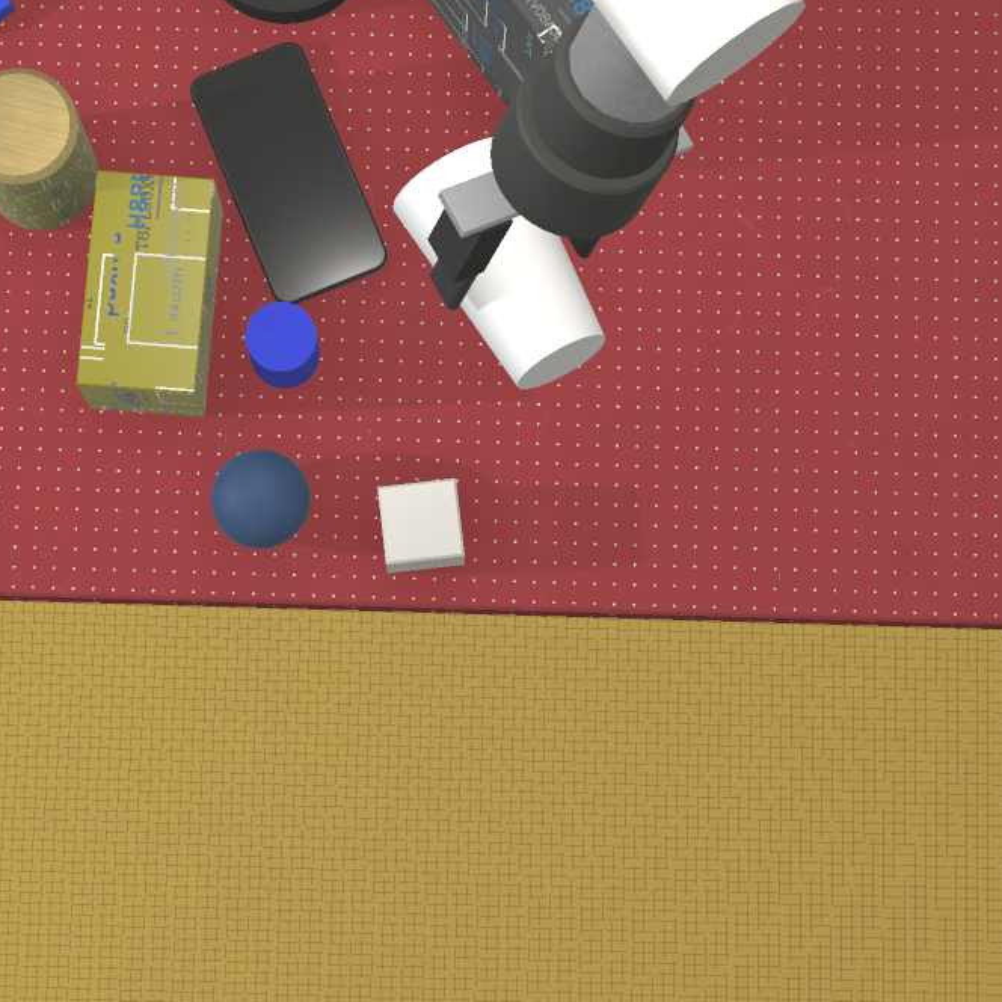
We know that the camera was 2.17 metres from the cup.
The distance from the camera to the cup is 2.17 metres.
